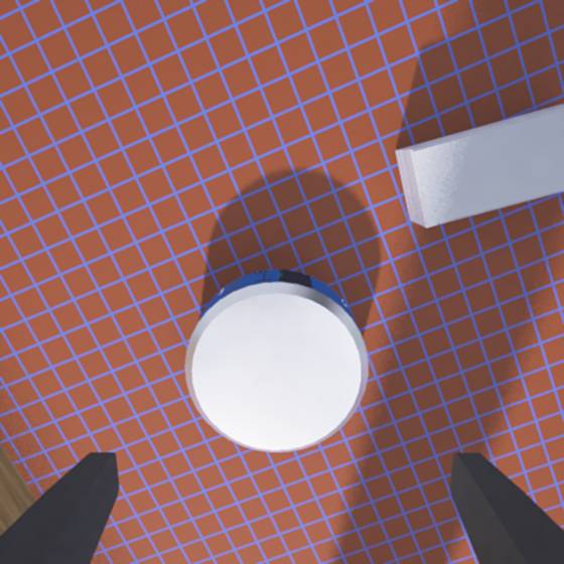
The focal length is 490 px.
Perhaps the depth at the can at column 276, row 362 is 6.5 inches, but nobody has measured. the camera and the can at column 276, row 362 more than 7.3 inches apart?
Yes
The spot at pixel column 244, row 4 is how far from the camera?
About 8.6 inches
